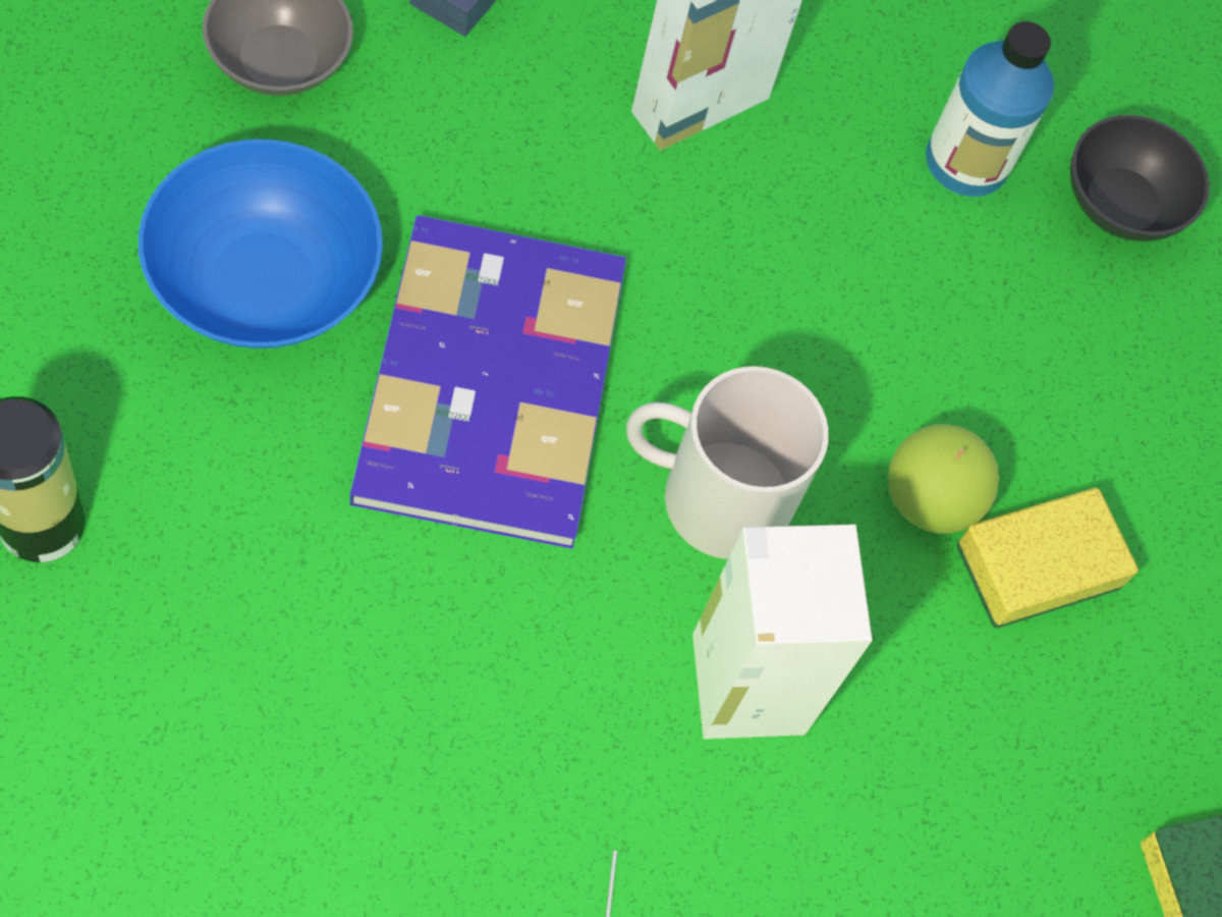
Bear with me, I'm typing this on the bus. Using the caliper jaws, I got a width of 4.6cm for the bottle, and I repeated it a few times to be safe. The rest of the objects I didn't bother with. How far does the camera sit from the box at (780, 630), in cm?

82cm

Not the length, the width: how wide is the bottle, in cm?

4.6cm

